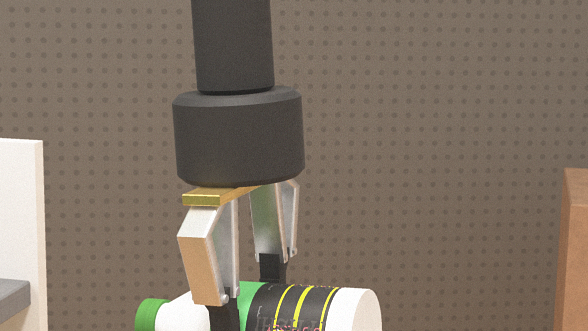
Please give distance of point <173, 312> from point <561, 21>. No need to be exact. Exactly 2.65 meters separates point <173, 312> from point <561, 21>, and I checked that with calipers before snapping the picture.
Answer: 2.65 meters
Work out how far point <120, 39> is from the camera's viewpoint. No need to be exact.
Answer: 2.9 meters
